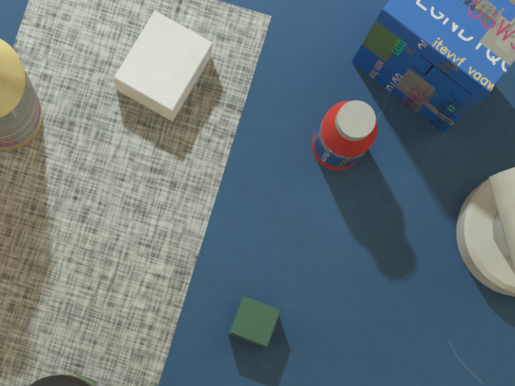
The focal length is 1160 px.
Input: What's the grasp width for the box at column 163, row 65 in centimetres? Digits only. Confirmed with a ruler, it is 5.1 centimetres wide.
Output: 5.1
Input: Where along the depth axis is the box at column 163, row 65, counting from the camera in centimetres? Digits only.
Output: 82.4
